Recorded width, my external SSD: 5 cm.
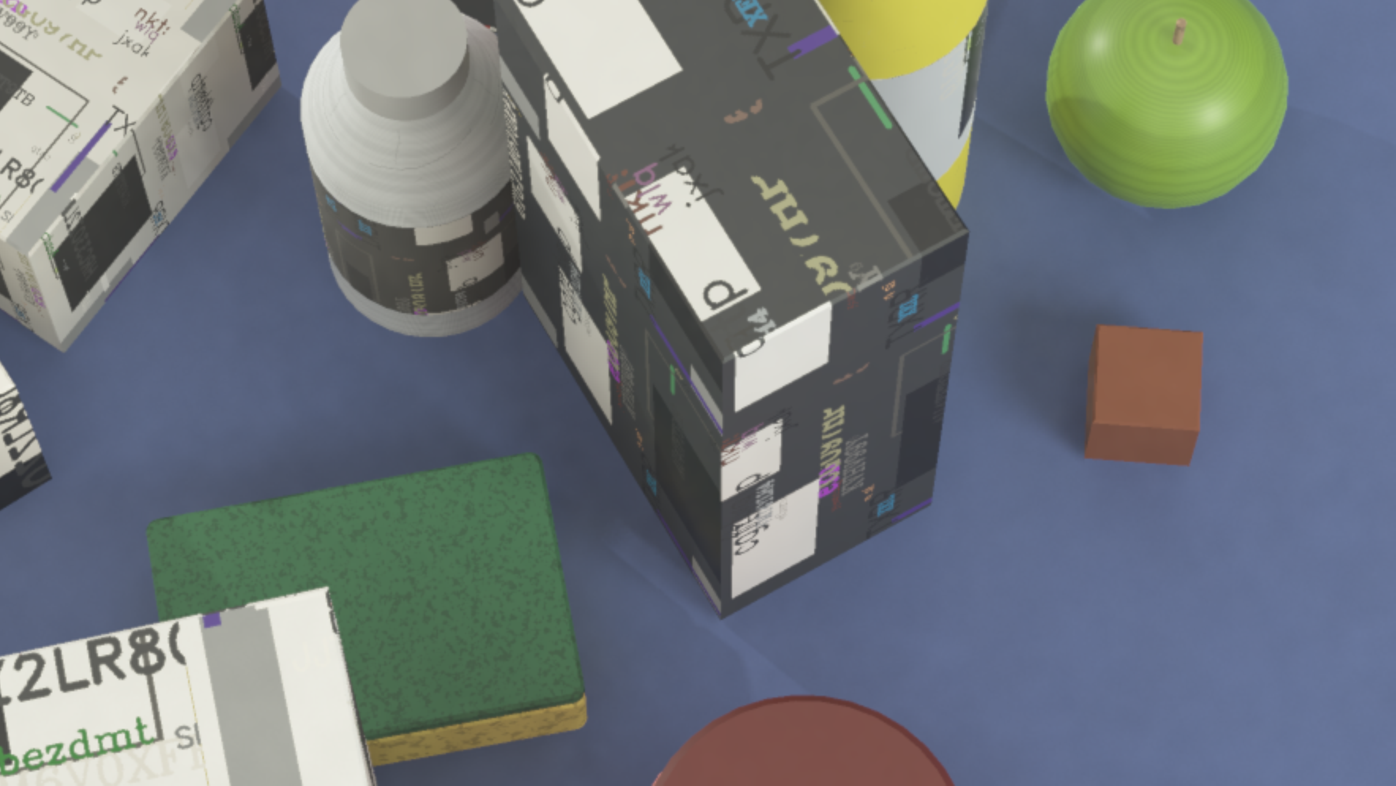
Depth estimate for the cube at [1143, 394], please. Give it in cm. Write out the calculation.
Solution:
Physical span ≈ 2.8 cm
Edges: (1088, 391), (1200, 399)
Span in pixels = √((1200 - 1088)² + (399 - 391)²) = 112 px
Focal length ≈ 4330 px
Distance from the camera = focal length · physical span / span in pixels = 4330 · 2.8 / 112 = 108.2 cm
